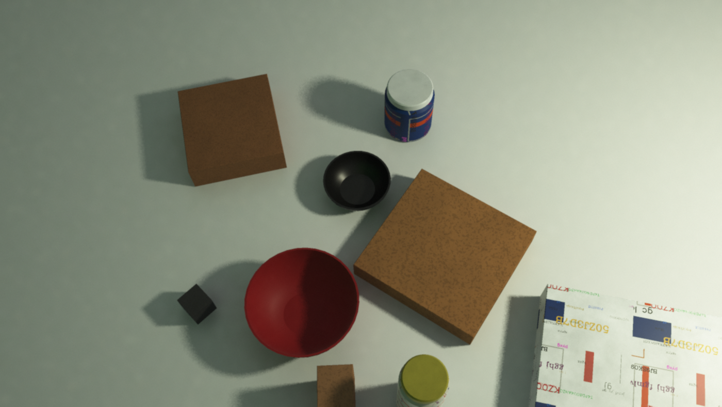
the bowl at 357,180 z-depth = 118.7 centimeters.
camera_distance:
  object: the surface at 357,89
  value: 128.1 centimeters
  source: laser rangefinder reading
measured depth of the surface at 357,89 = 128.1 centimeters.
